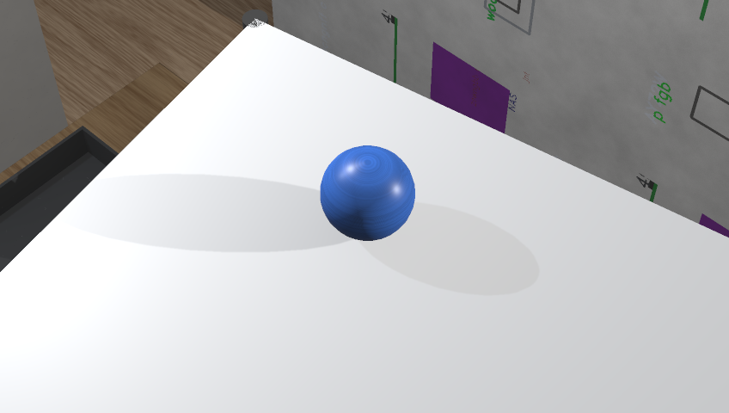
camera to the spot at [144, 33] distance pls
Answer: 2480 mm
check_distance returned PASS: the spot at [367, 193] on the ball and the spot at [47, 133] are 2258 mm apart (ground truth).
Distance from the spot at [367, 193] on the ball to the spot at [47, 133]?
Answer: 2258 mm
